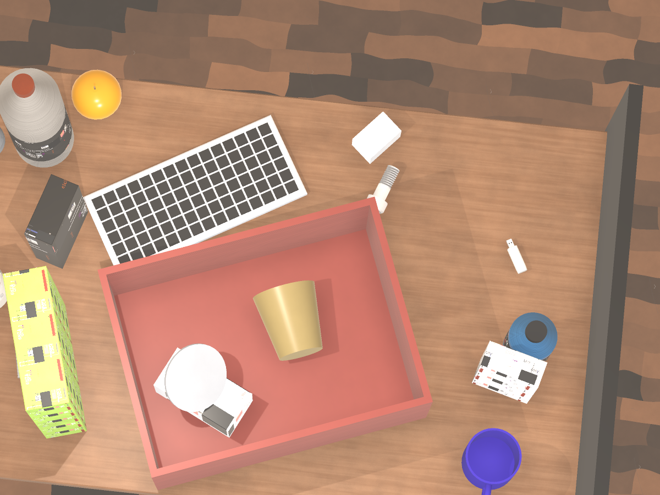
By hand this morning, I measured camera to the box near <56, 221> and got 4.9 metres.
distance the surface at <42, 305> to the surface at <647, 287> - 2 metres.
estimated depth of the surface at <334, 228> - 5.1 metres.
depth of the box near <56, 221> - 4.9 metres.
